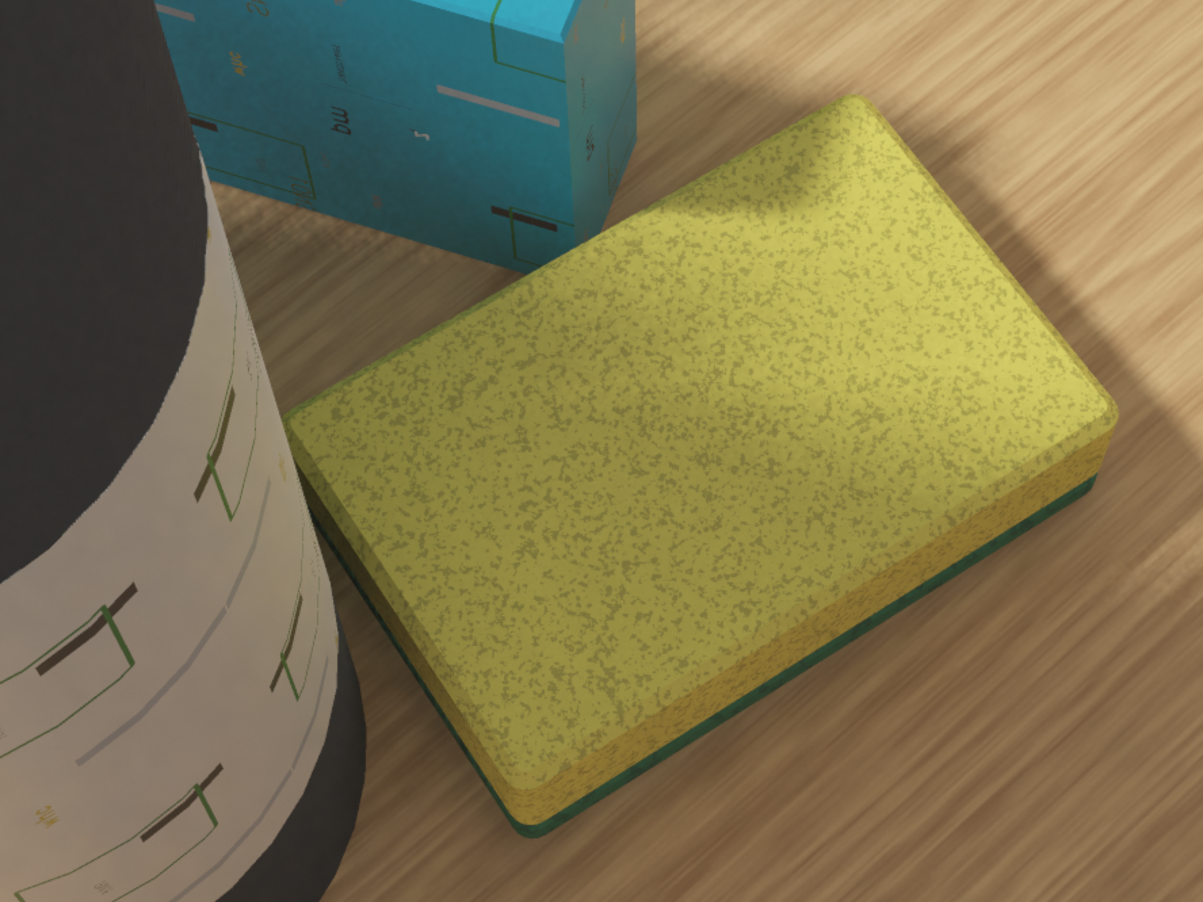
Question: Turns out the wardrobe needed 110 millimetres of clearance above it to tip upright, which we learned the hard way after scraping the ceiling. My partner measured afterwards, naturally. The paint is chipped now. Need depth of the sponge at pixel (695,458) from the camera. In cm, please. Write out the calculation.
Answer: True size ≈ 7.3 cm
Endpoints: (578, 247), (833, 651)
Size in the image = √((833 − 578)² + (651 − 247)²) = 478 px
Focal length ≈ 2620 px
Distance = focal length × true size / size in the image = 2620 × 7.3 / 478 = 40.0 cm
